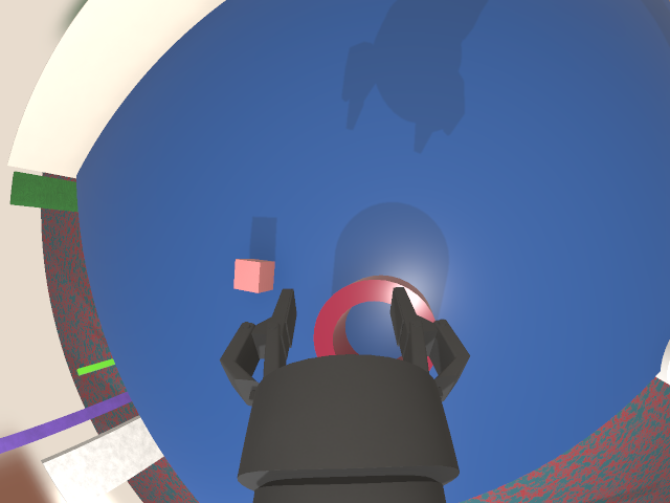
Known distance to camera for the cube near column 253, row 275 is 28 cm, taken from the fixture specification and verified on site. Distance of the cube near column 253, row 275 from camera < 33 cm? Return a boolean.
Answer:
true
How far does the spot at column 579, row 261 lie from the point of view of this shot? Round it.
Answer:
21 cm
